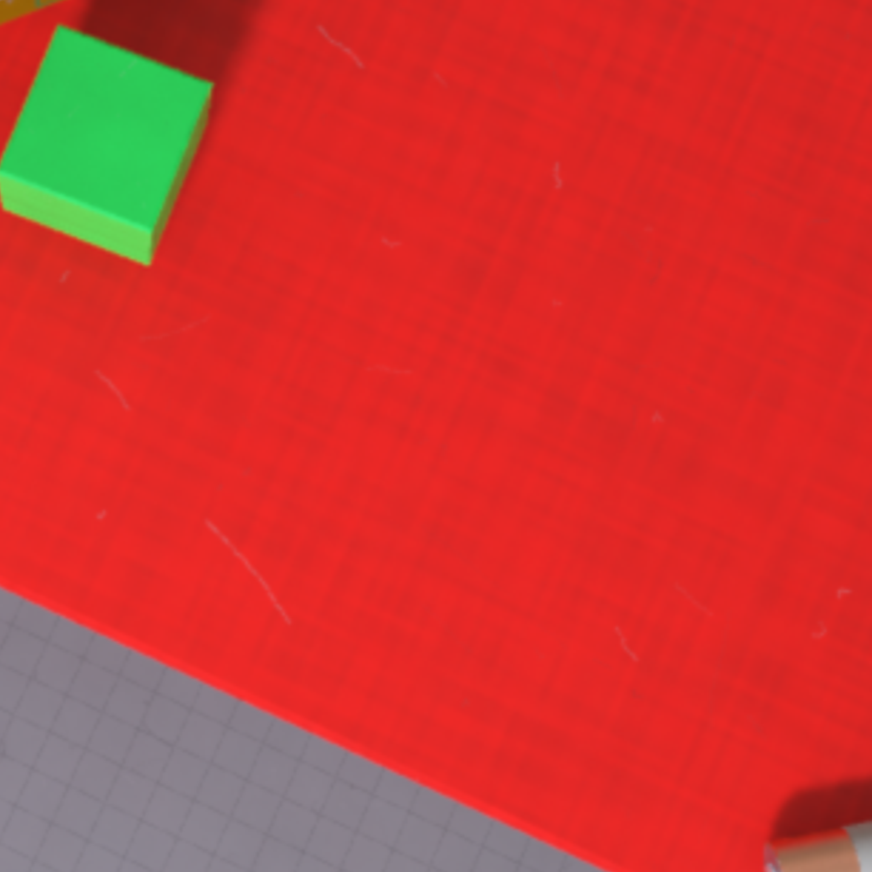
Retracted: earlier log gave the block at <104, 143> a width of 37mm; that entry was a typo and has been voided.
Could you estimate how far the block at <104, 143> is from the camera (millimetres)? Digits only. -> 641
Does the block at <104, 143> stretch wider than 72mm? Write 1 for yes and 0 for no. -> 0
